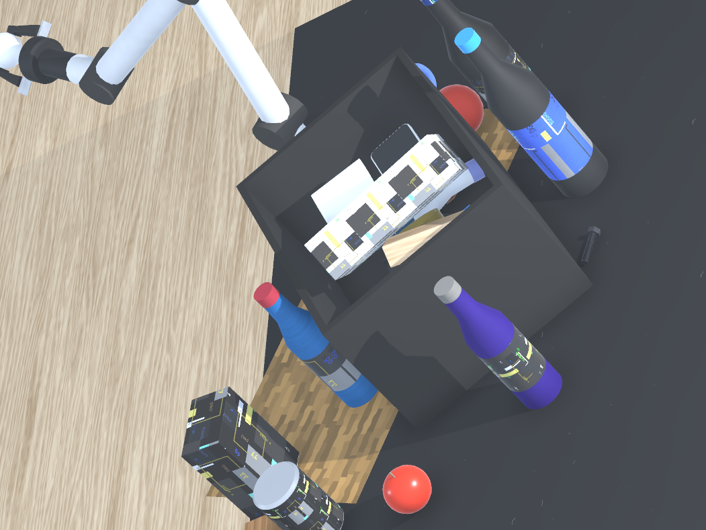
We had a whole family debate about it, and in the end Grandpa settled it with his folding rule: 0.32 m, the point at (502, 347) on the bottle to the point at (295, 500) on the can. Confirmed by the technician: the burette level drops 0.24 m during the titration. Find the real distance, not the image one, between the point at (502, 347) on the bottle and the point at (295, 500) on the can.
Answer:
0.32 m
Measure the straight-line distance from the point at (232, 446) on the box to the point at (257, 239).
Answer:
Straight line: 2.05 m.
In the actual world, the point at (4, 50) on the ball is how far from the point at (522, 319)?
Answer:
It comes to 1.02 m.
